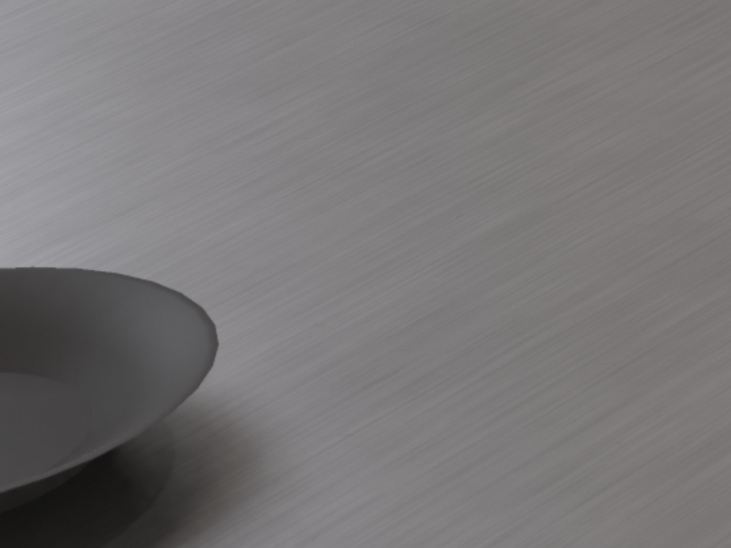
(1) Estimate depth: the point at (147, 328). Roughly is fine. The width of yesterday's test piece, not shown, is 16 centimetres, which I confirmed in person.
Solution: About 104 centimetres
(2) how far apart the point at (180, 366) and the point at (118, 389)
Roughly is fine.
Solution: About 2 centimetres
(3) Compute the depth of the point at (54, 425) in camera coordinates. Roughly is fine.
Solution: About 102 centimetres
